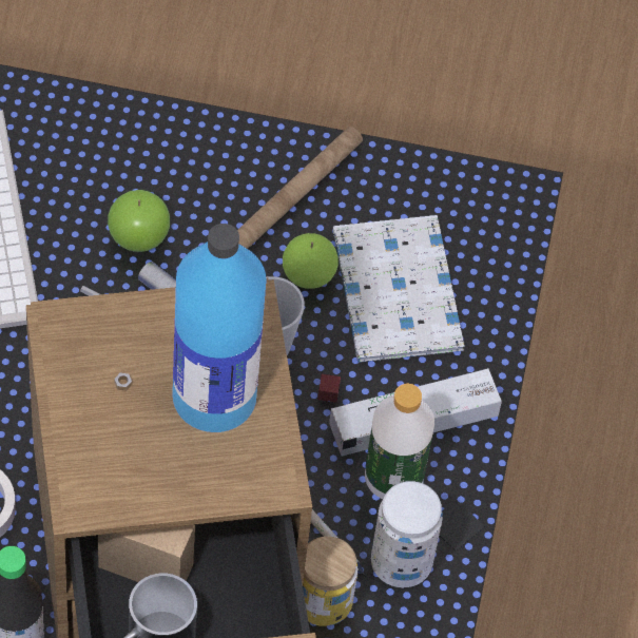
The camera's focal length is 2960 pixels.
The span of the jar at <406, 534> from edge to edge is 0.07 metres.
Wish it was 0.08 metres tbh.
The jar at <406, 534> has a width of 0.07 metres.
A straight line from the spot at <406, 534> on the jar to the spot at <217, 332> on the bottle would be 0.44 metres long.
